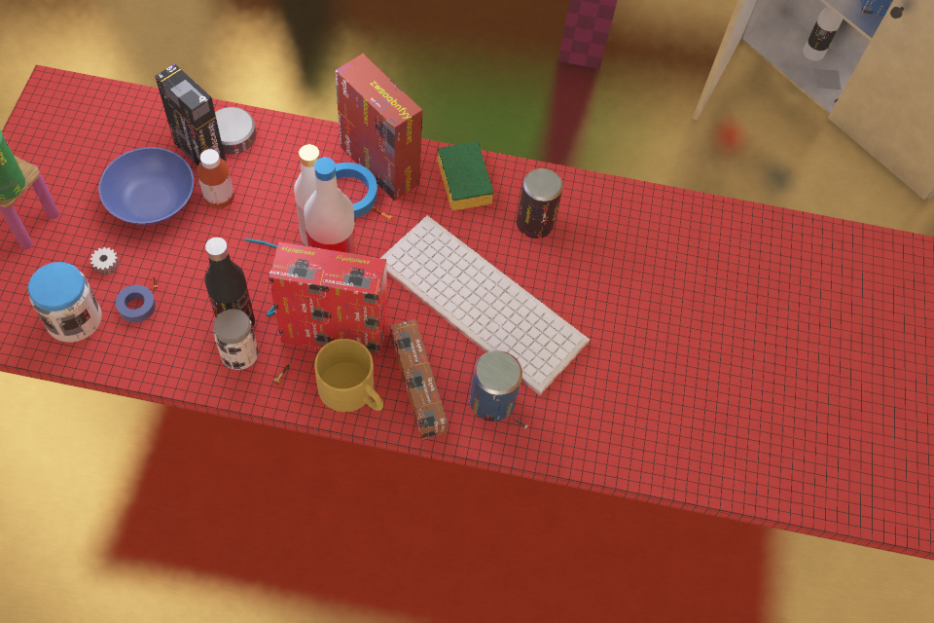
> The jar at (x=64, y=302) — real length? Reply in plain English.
Looks like 13 cm.
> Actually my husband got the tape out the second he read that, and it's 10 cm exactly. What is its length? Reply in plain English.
I'll go with the given 10 cm.
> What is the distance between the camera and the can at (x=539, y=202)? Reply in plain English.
135 cm from the camera.
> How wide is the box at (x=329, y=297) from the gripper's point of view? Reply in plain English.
13 cm wide.
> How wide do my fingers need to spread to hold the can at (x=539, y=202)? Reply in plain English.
5 cm
